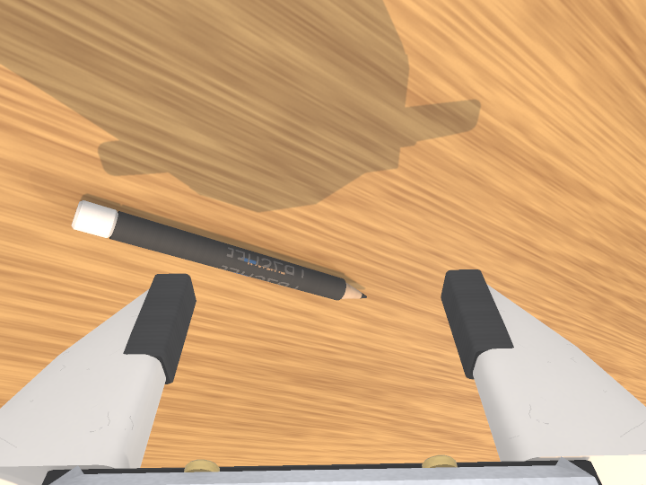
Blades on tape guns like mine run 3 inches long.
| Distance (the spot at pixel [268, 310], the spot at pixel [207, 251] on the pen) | 2 inches |
